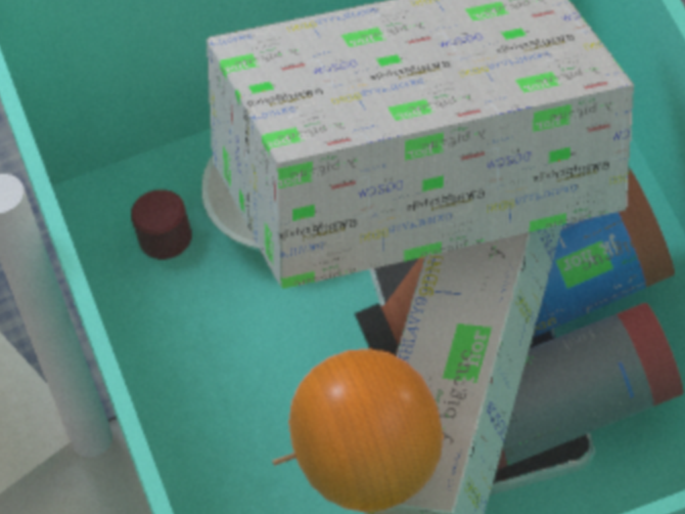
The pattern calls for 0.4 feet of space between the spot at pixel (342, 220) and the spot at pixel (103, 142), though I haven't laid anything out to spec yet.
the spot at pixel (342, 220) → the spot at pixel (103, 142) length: 0.9 feet
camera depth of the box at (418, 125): 4 feet
